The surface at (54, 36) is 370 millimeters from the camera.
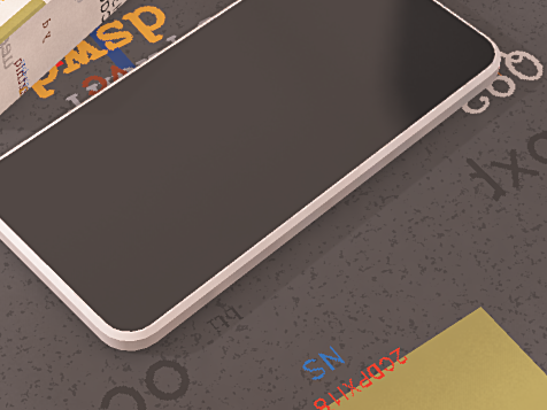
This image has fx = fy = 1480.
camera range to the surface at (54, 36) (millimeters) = 370
